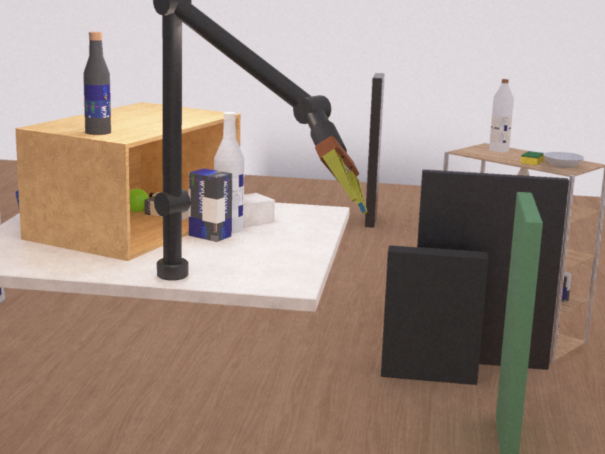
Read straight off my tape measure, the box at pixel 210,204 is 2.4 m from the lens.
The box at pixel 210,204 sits 2.4 m from the camera.
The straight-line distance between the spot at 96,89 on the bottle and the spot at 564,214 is 2.2 m.
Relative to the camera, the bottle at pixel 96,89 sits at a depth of 2.2 m.
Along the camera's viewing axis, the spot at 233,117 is 2.4 m out.
